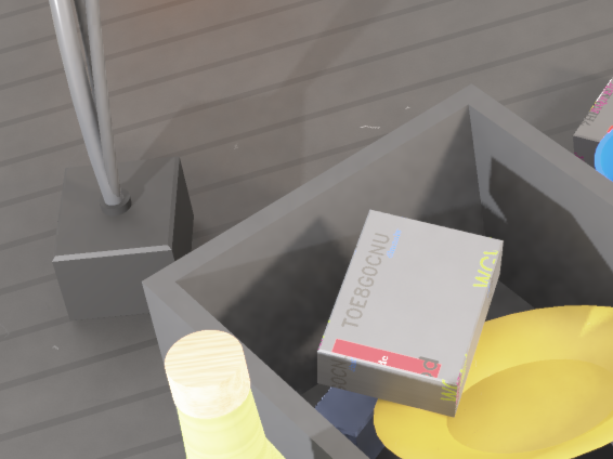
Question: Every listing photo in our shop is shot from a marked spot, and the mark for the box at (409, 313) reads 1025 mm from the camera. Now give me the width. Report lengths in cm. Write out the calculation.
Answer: Depth: about 102.5 cm (given)
Opposite edges: (340, 289), (480, 334)
Size in the image = sqrt((480 - 340)^2 + (334 - 289)^2) = 147 px
Focal length: about 2250 px
Actual size = depth * size in the image / focal length = 102.5 * 147 / 2250 = 6.7 cm
